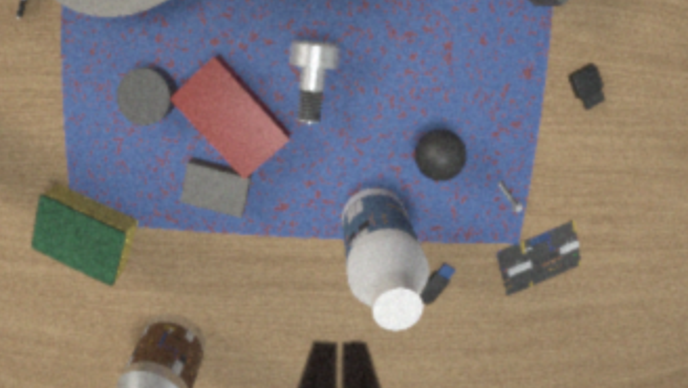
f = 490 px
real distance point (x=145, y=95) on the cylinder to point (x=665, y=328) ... 62.1 cm.
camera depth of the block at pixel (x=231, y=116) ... 36.7 cm.
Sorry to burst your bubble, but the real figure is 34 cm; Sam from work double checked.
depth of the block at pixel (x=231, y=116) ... 34 cm.
